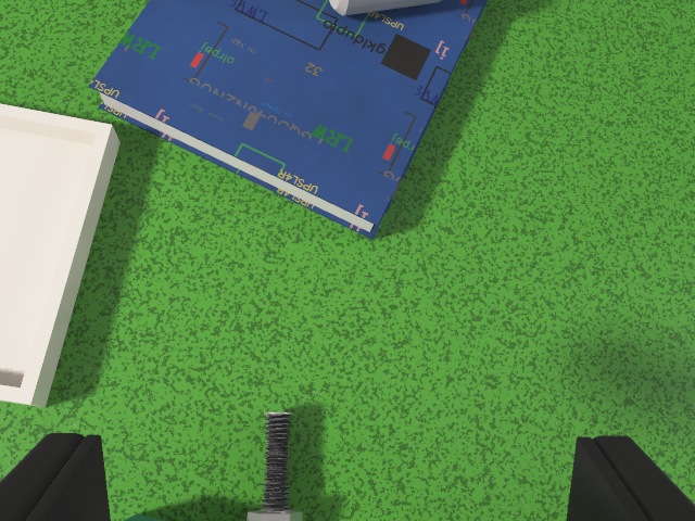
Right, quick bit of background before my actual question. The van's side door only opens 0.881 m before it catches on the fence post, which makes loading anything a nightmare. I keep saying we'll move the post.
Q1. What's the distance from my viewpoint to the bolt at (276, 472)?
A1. about 0.207 m

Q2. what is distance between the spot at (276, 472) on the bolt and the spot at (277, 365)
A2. about 0.038 m

